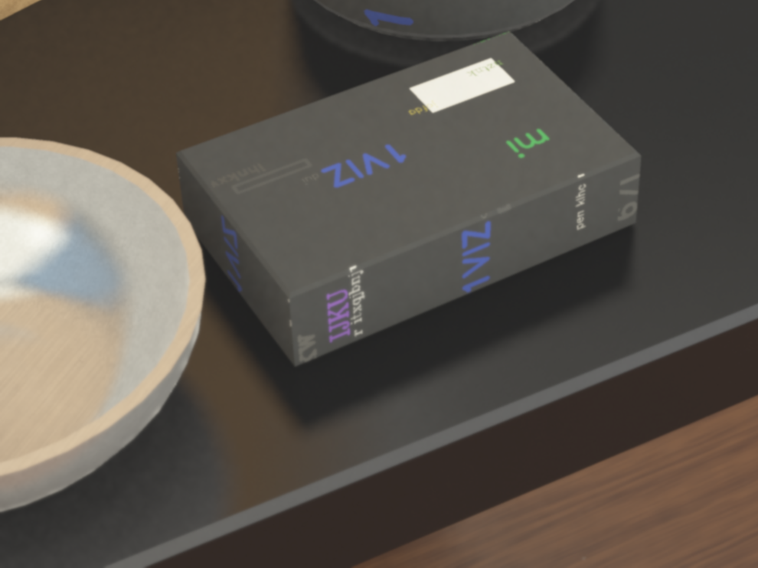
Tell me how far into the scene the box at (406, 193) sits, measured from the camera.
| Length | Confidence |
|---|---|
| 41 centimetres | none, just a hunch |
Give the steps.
True span ≈ 9.0 cm
Edge pixels: (219, 266), (591, 109)
Apparent span = √((591 − 219)² + (266 − 109)²) = 404 px
Focal length ≈ 1920 px
Distance from the camera = focal length × true span / apparent span = 1920 × 9.0 / 404 = 42.8 cm
